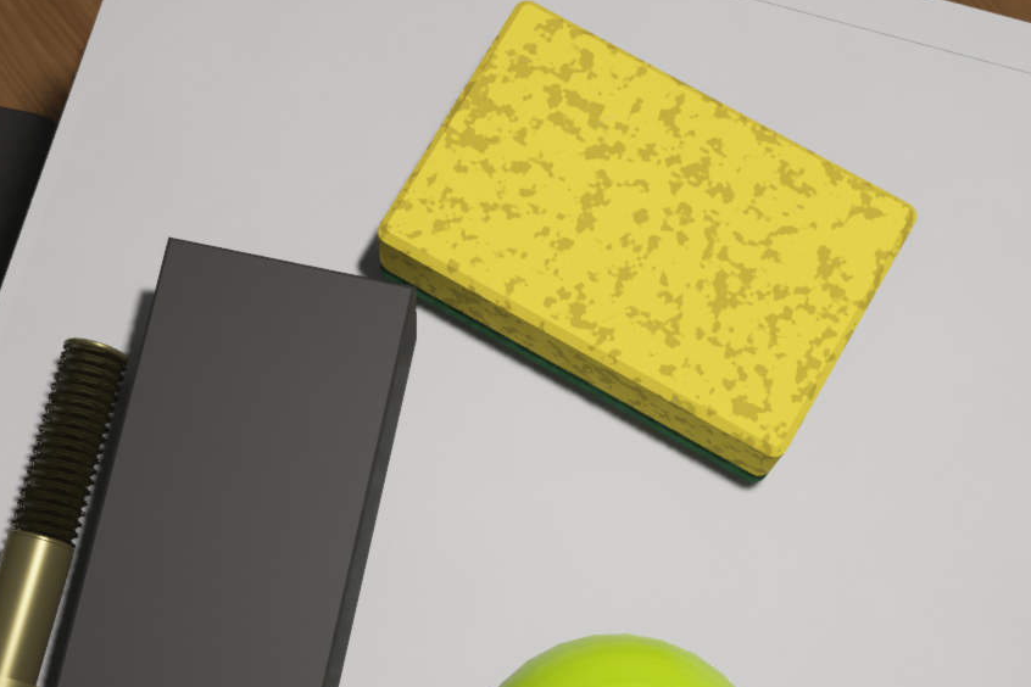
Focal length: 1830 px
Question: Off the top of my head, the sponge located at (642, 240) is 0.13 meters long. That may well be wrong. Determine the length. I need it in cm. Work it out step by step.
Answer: Distance: about 41.2 cm
Edge pixels: (440, 125), (842, 350)
Size in pixels = sqrt((842 - 440)^2 + (350 - 125)^2) = 461 px
Physical size = distance * size in pixels / focal length = 41.2 * 461 / 1830 = 10.4 cm
